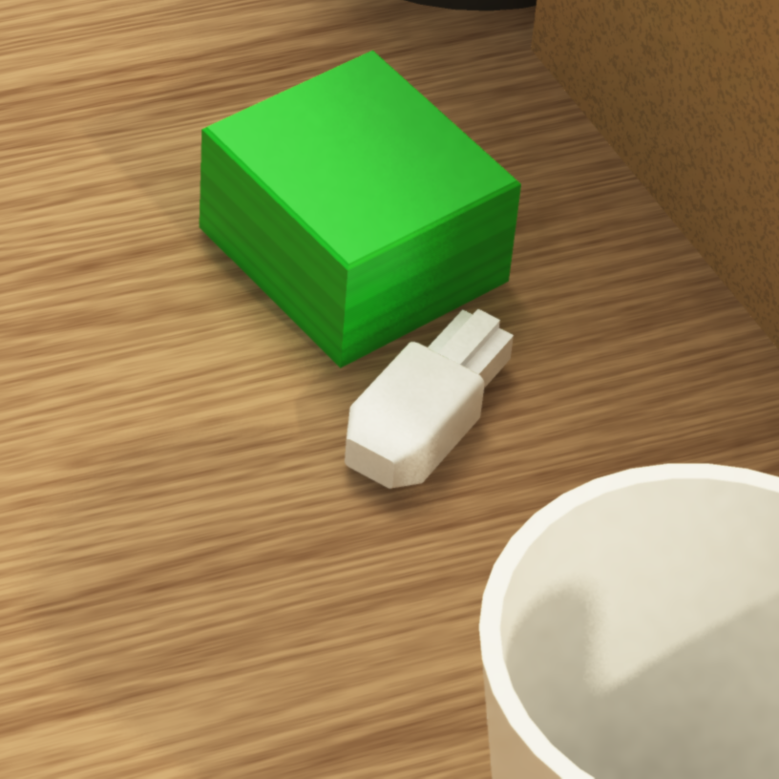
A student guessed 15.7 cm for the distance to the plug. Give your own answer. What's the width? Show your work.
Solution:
Distance from the camera: about 58.8 cm
Edges: (390, 364), (467, 431)
Span in pixels = sqrt((467 - 390)^2 + (431 - 364)^2) = 102 px
Focal length: about 3110 px
Actual span = distance from the camera * span in pixels / focal length = 58.8 * 102 / 3110 = 1.9 cm
